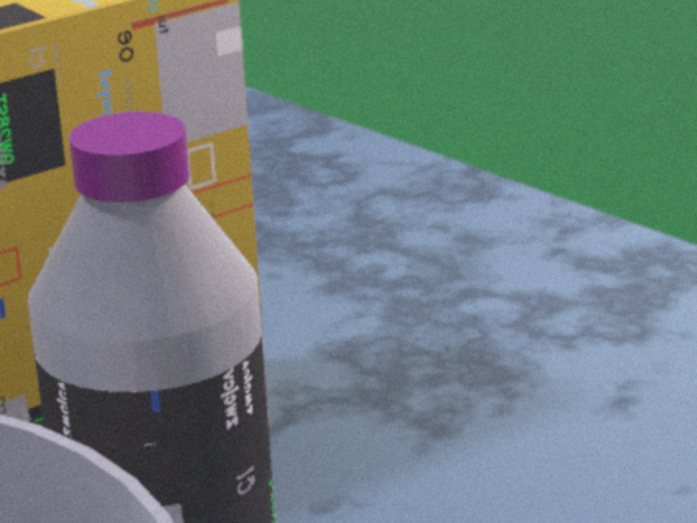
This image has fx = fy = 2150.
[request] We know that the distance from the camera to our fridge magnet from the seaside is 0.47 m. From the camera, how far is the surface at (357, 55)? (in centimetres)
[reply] 307.7
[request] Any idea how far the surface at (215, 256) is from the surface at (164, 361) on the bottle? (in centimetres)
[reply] 3.1
